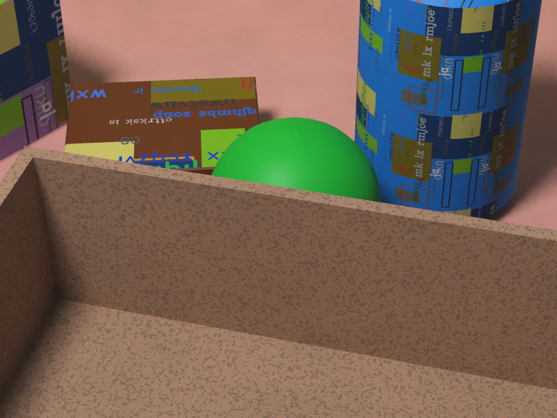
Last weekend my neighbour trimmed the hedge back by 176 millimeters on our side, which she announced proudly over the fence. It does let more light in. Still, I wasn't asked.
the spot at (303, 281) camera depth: 486 millimeters
